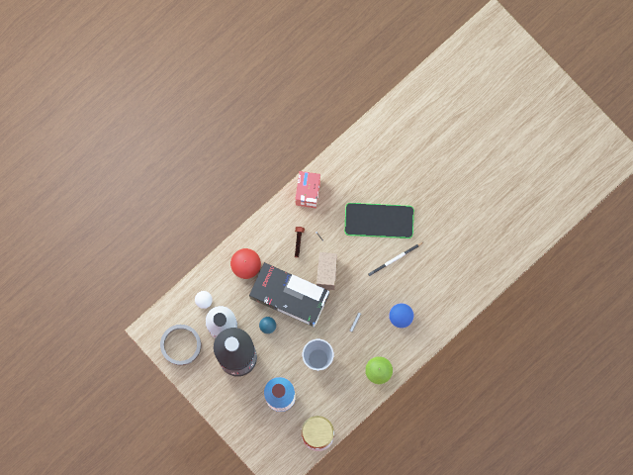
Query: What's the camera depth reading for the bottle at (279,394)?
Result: 4.68 meters.
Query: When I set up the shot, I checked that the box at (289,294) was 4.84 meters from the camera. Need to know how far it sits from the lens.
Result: 4.84 meters.
